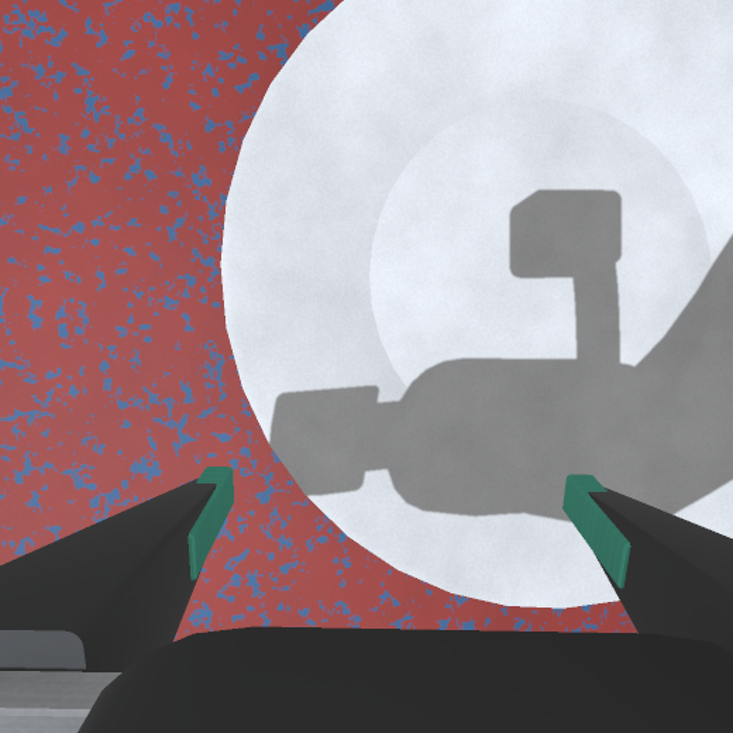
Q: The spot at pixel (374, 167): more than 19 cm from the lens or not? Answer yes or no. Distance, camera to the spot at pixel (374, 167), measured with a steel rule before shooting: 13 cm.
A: no
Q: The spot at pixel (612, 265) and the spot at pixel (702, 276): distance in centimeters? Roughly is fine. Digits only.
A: 3
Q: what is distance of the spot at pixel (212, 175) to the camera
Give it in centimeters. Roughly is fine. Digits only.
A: 13
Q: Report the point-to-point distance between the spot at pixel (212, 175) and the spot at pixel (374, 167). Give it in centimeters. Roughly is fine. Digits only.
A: 4
